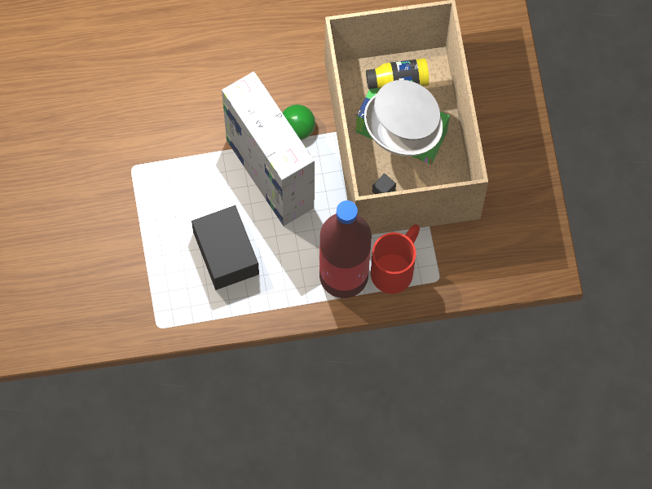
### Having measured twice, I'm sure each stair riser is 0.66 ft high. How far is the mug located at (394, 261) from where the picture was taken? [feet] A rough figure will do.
12

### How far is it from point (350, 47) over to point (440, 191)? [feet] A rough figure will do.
1

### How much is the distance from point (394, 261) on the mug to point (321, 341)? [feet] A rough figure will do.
2

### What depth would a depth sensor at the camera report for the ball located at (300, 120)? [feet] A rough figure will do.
12

